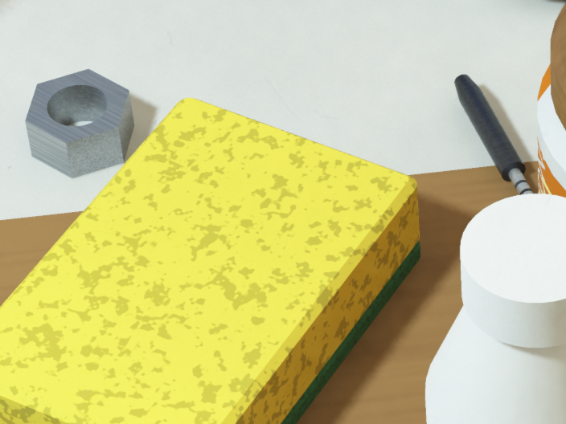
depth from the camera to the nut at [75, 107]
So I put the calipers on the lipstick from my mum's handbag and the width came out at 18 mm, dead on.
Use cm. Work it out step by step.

Actual span ≈ 2.9 cm
Edges: (27, 133), (132, 113)
Span in pixels = √((132 − 27)² + (133 − 113)²) = 107 px
Focal length ≈ 2890 px
Depth = focal length × actual span / span in pixels = 2890 × 2.9 / 107 = 78.3 cm
